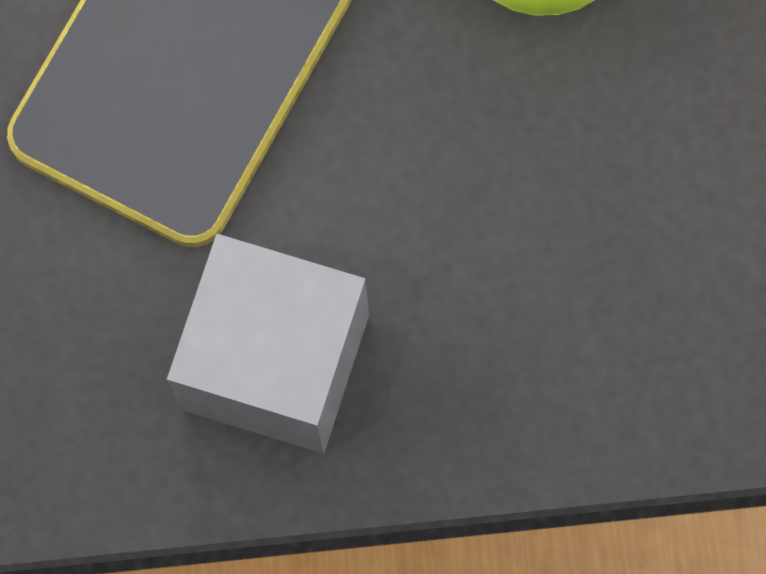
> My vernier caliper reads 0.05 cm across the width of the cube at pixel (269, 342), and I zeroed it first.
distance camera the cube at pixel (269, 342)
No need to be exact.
0.74 m
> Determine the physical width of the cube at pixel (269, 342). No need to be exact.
I think there's been a mix-up: it looks like 0.05 m, not 0.05 cm.
